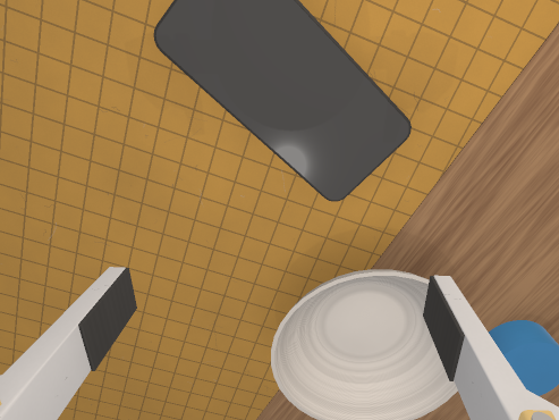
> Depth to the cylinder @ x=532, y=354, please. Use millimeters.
273 millimeters
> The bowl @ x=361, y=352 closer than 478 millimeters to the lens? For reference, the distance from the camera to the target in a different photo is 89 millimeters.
yes
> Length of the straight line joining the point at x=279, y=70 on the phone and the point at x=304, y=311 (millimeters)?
171 millimeters
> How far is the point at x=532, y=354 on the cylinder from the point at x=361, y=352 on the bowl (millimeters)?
132 millimeters
